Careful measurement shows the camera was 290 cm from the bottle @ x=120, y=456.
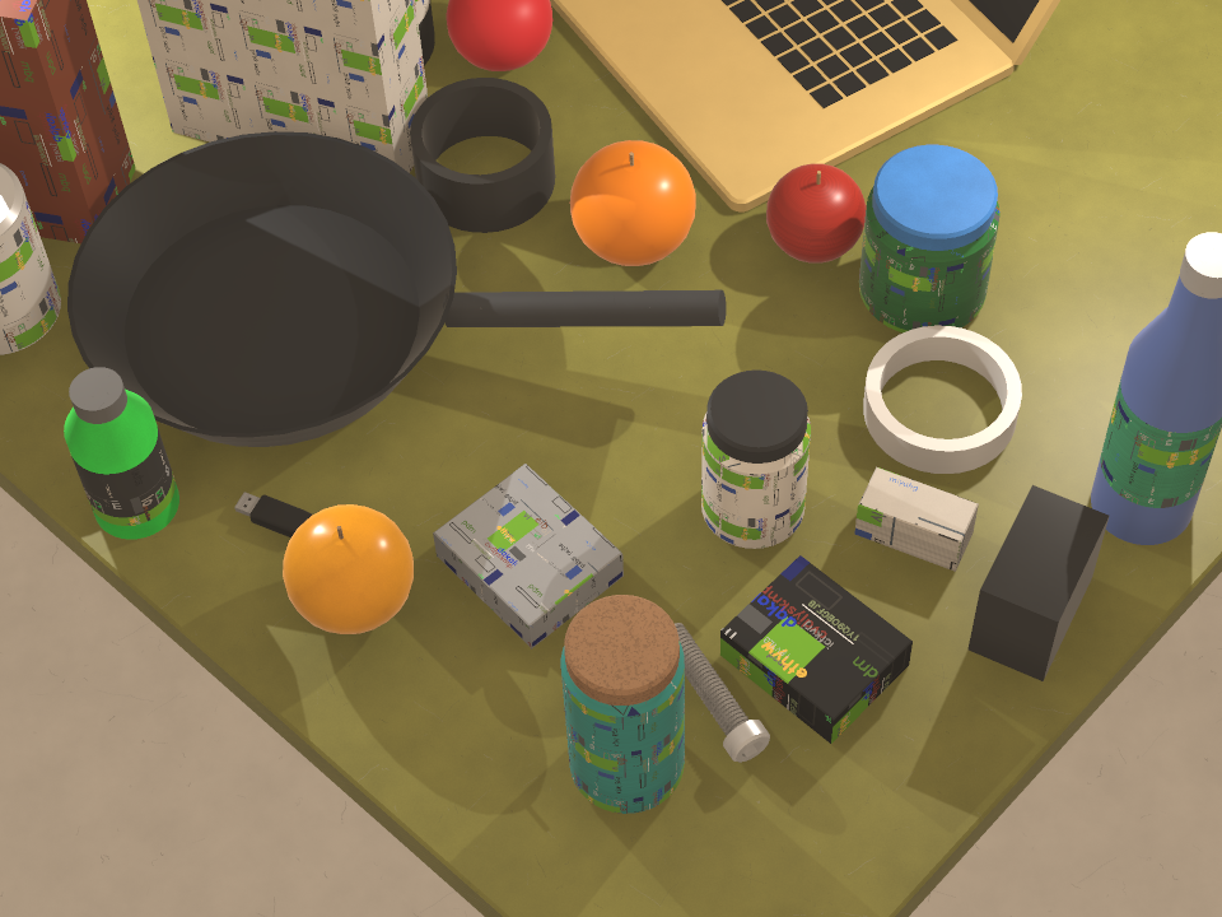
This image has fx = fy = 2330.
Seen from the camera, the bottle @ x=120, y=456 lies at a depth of 290 cm.
